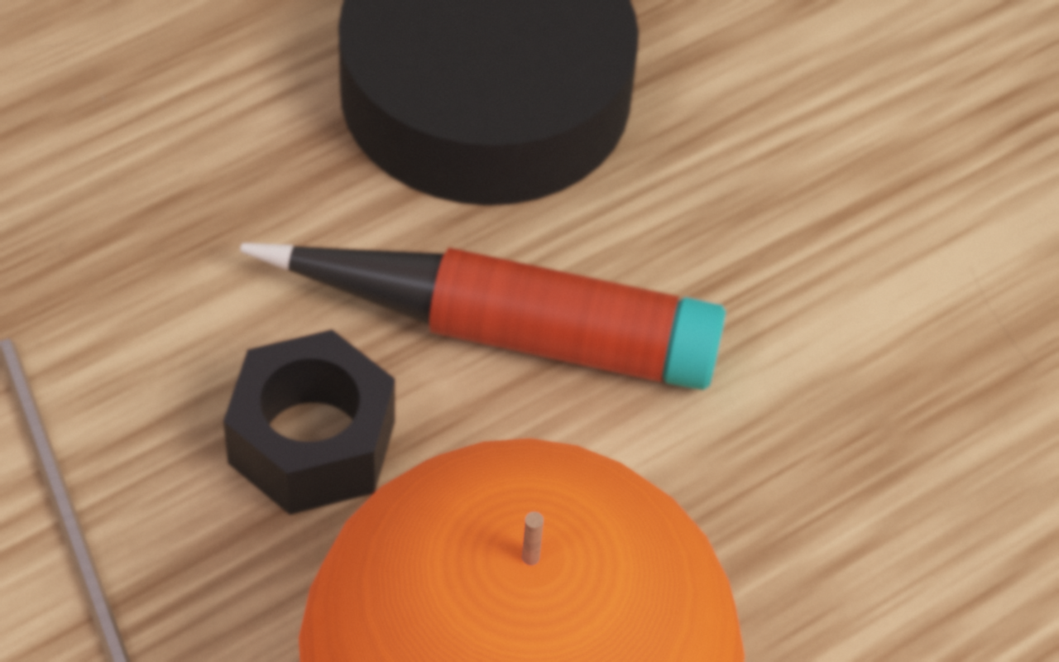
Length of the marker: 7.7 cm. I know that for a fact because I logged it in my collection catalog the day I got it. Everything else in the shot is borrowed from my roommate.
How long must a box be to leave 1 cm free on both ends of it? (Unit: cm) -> 9.7 cm
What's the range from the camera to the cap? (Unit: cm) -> about 38.9 cm
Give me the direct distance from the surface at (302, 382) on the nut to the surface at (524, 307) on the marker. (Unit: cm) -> about 3.6 cm
